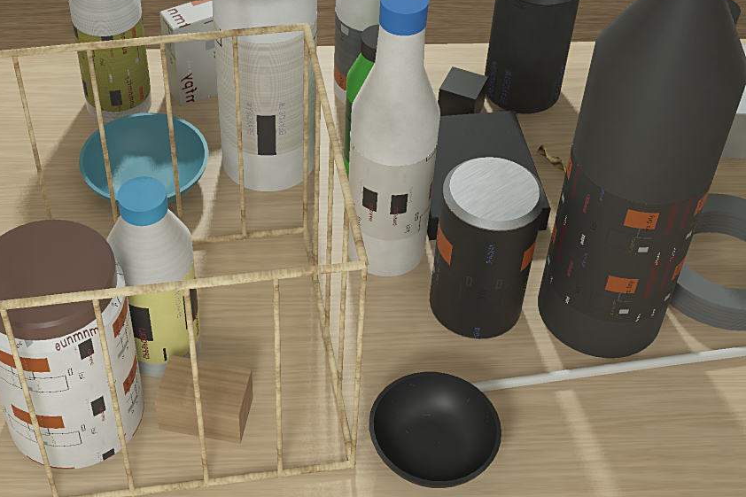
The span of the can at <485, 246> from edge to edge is 6.3 cm.
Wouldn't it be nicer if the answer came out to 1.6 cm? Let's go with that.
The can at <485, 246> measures 6.3 cm across.
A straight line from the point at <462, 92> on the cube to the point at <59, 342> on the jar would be 43.8 cm long.
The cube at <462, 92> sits 96.2 cm from the camera.
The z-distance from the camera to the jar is 65.7 cm.
